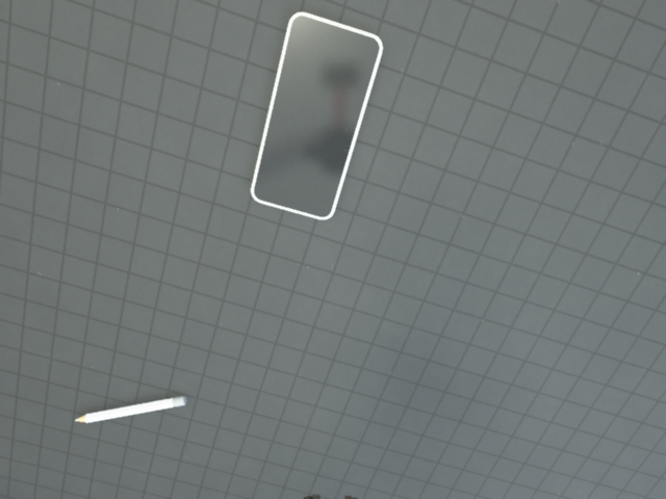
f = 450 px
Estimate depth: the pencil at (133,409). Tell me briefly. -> Around 45.4 cm.
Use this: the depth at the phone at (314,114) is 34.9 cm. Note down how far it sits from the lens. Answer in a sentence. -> You said it's 34.9 cm.
